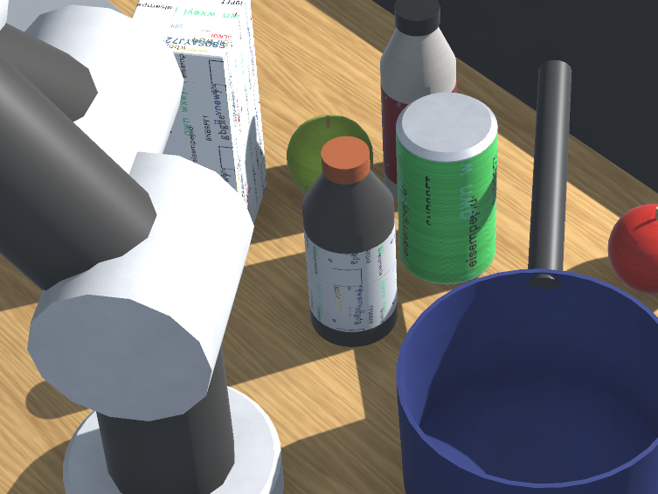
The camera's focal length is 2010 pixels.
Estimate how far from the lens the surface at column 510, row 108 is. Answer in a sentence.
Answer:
In camera coordinates, the surface at column 510, row 108 has a depth of 58 inches.
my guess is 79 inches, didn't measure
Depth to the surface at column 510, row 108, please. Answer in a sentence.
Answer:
Seen from the camera, the surface at column 510, row 108 lies at a depth of 58 inches.
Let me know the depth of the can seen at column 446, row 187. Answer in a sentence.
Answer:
The range from the camera to the can seen at column 446, row 187 is 51 inches.
